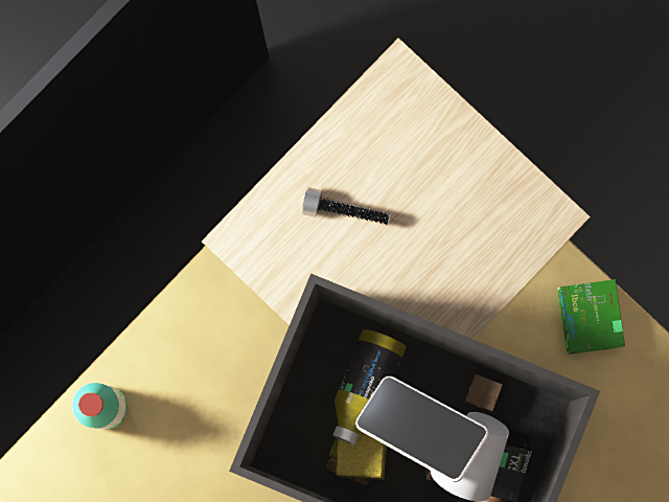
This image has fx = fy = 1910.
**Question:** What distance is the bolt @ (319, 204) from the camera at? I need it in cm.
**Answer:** 254 cm.

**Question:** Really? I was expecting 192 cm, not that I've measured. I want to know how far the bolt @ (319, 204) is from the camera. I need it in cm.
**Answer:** 254 cm.

